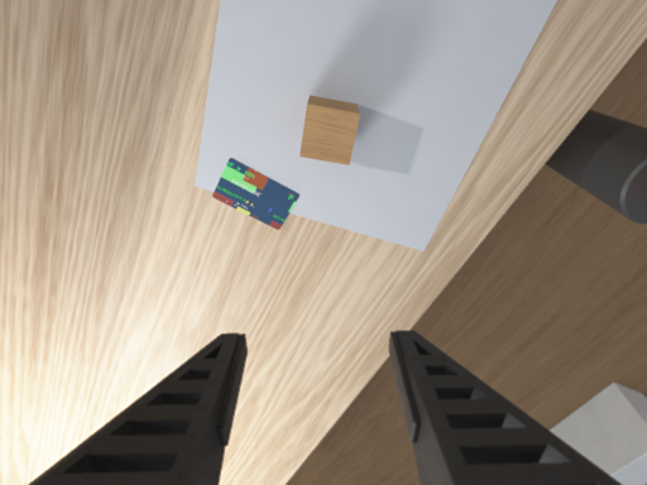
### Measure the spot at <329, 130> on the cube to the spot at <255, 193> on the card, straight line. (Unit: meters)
Straight-line distance, the spot at <329, 130> on the cube to the spot at <255, 193> on the card: 0.125 meters.

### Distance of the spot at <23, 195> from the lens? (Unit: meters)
The z-distance from the camera to the spot at <23, 195> is 0.424 meters.

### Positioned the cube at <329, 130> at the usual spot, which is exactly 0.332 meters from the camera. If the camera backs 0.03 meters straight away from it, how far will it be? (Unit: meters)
That comes to 0.362 meters.

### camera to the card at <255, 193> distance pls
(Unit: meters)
The depth at the card at <255, 193> is 0.415 meters.

